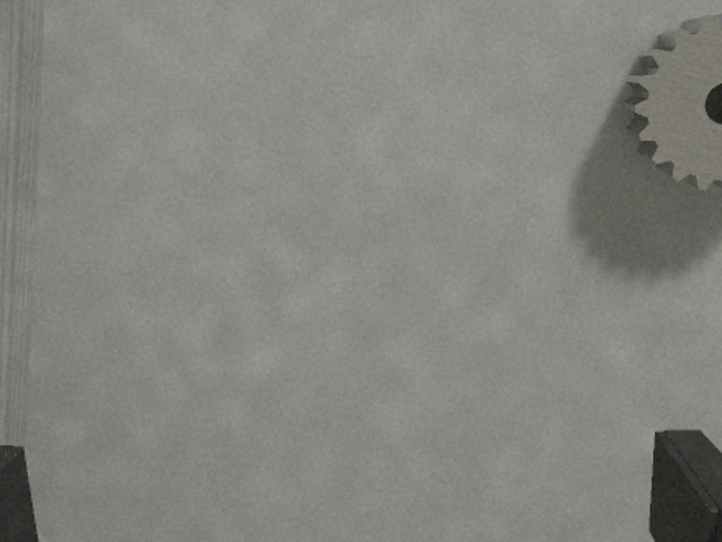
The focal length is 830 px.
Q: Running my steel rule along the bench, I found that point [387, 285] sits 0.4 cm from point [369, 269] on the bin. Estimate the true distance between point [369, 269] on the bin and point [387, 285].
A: 0.4 cm
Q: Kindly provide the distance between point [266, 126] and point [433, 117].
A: 2.7 cm
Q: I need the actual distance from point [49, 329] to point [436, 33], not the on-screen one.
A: 8.4 cm
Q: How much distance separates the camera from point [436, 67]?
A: 12.7 cm
